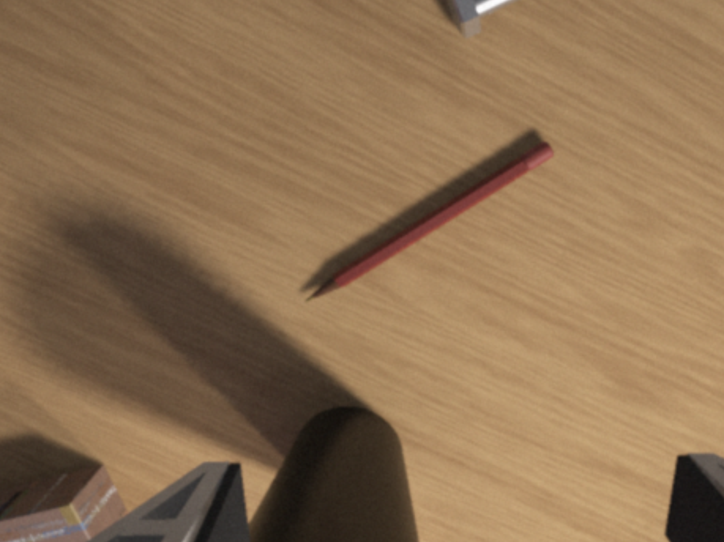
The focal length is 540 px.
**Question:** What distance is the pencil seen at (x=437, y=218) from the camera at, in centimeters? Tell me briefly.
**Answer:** The pencil seen at (x=437, y=218) sits about 25.4 centimeters away.

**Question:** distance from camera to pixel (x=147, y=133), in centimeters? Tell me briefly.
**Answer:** 26.2 centimeters, roughly.

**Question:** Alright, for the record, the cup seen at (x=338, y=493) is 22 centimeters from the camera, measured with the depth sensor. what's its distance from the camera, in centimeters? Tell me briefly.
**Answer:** The camera is 22 centimeters from the cup seen at (x=338, y=493).

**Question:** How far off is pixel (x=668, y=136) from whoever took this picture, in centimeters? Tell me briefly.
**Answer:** The depth is 24.8 centimeters.

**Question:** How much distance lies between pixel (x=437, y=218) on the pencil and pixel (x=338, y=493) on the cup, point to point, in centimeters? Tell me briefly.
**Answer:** Straight line: 13.2 centimeters.

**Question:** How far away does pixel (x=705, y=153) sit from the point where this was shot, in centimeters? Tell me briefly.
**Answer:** The depth is 24.8 centimeters.

